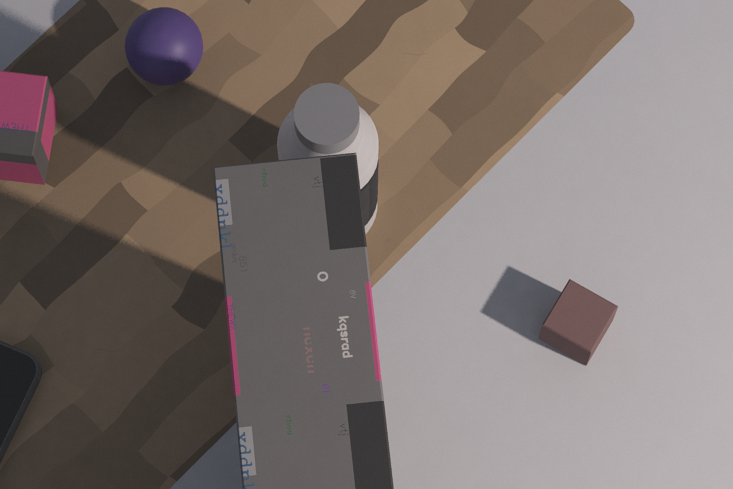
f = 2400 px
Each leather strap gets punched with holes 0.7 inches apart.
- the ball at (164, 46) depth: 47.4 inches
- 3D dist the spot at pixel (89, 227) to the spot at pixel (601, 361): 10.5 inches
